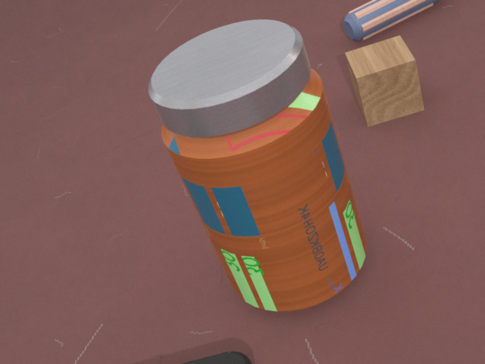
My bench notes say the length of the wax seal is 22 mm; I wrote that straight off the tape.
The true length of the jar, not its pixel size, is 112 mm.
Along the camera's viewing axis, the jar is 209 mm out.
